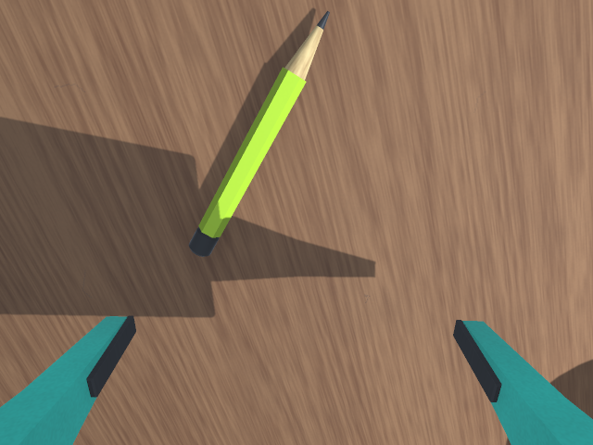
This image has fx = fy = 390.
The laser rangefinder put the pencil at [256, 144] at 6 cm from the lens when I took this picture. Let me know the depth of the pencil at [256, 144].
6 cm
